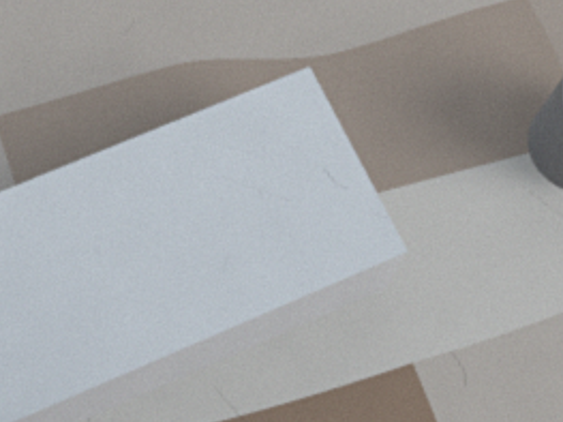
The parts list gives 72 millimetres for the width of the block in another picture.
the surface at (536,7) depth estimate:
308 millimetres
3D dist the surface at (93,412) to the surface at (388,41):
140 millimetres
